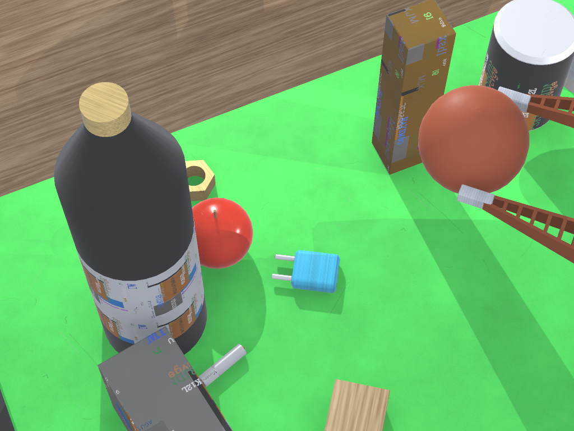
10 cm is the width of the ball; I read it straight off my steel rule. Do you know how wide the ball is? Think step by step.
Real span ~ 10.0 cm, as given
There's nothing to calculate: the width is 10.0 cm.
